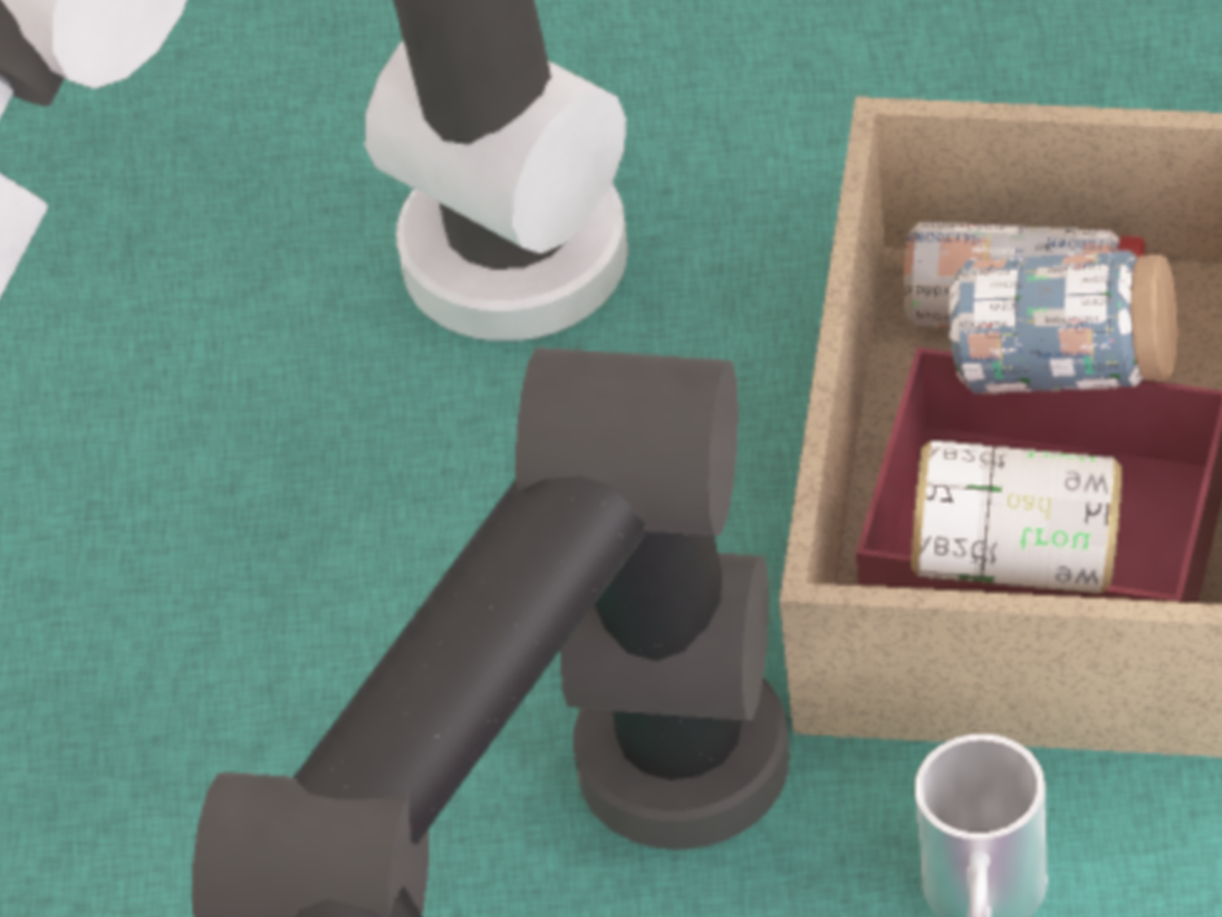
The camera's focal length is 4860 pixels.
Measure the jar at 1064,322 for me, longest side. Approximately 0.4 feet.
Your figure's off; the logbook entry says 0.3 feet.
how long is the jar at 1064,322 It's 0.3 feet long.
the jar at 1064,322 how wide 0.2 feet wide.
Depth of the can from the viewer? The camera is 6.2 feet from the can.
